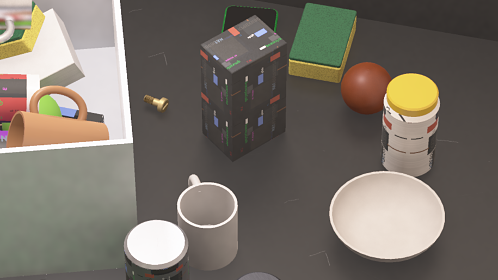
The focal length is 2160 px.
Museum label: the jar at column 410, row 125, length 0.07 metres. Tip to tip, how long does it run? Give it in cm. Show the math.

Real span = 7.0 cm (from the question)
Answer: 7.0 cm
